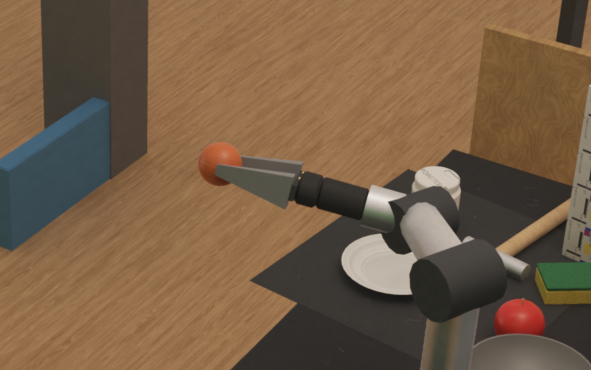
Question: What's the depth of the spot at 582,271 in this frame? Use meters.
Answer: 2.43

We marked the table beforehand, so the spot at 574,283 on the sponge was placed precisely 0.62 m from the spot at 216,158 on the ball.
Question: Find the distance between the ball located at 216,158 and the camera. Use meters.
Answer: 2.1

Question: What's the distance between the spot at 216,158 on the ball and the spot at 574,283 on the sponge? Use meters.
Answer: 0.62

